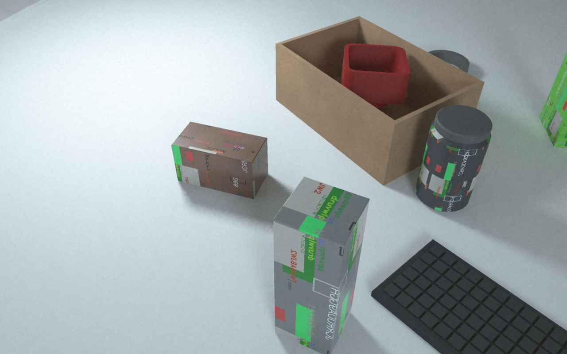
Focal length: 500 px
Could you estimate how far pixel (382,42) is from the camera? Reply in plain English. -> 94.7cm, roughly.
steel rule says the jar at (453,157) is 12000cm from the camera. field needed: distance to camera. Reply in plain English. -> That 12000cm doesn't fit this picture. I'd estimate 67.8cm.
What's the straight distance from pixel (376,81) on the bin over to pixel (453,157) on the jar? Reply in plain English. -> That's roughly 19.8cm.
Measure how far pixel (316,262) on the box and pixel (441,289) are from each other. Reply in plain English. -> 23.6cm
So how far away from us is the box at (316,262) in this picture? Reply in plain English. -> 47.8cm, roughly.
